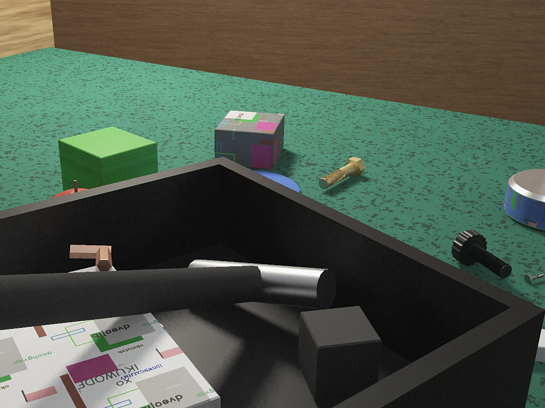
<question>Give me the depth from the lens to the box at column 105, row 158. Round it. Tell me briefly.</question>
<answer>Close to 64 centimeters.</answer>
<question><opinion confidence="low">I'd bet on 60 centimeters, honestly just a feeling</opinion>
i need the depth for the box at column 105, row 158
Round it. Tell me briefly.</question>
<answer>Estimated at 64 centimeters.</answer>
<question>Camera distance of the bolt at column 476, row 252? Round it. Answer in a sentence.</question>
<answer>It's about 57 centimeters away.</answer>
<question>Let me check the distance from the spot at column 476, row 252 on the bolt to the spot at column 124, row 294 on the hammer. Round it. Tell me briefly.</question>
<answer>About 31 centimeters.</answer>
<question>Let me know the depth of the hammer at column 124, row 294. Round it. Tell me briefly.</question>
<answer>Somewhere near 37 centimeters.</answer>
